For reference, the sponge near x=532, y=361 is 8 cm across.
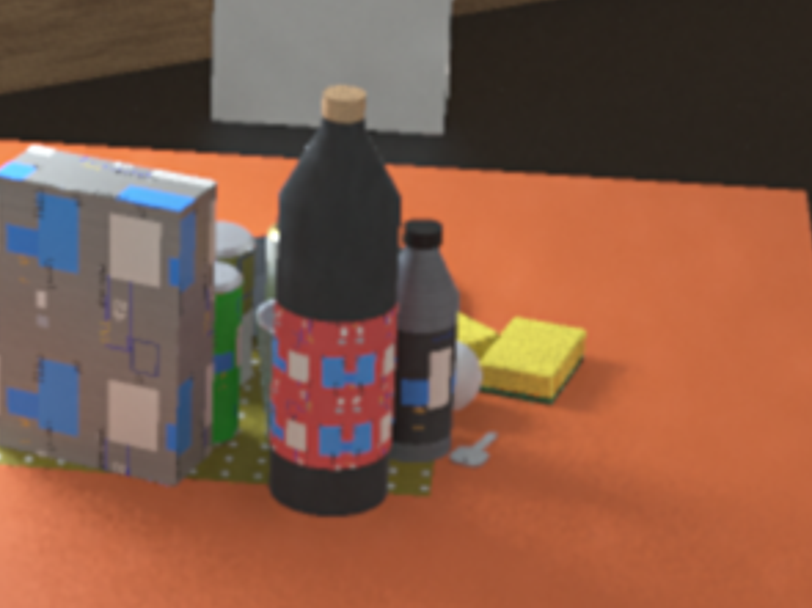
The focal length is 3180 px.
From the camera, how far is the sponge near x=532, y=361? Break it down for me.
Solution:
Real size ≈ 8.0 cm (your figure)
Edges: (487, 353), (576, 369)
Size in the image = sqrt((576 - 487)^2 + (369 - 353)^2) = 90 px
Distance from the camera = focal length * real size / size in the image = 3180 * 8.0 / 90 = 282.7 cm
